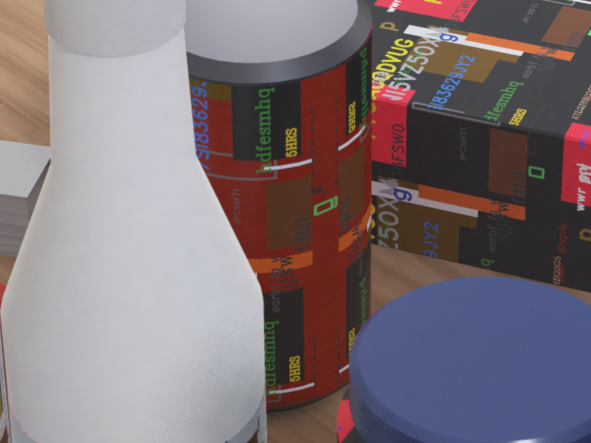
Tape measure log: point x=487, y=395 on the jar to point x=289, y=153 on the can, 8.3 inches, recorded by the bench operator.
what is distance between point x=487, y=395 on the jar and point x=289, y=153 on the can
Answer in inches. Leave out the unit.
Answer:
8.3
